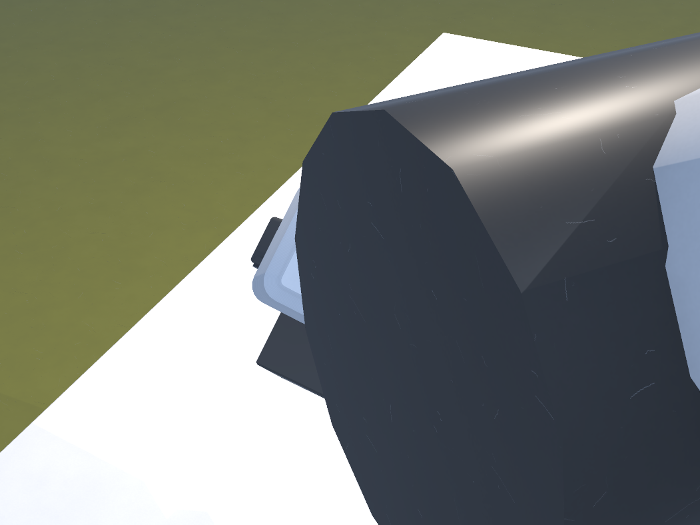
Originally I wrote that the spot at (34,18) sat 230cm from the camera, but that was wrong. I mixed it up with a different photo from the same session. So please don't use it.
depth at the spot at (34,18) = 285.5cm
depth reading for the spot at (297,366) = 46.1cm
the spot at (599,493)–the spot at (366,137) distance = 7.3cm
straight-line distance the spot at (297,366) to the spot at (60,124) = 201.8cm
